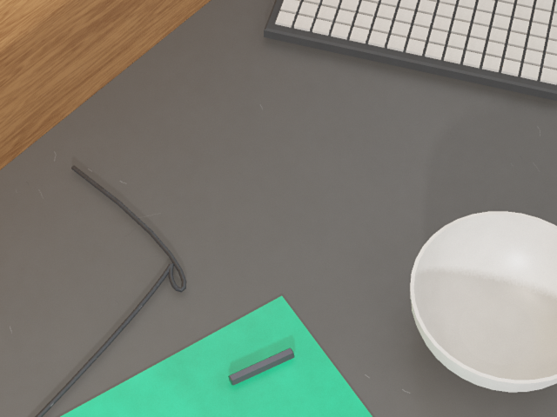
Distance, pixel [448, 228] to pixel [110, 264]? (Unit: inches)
My estimate is 12 inches.

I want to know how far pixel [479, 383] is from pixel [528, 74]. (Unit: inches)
Estimated: 14 inches.

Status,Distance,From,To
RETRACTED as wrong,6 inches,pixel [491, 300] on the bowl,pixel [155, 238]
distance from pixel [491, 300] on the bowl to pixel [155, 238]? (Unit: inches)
Around 12 inches, point to point.

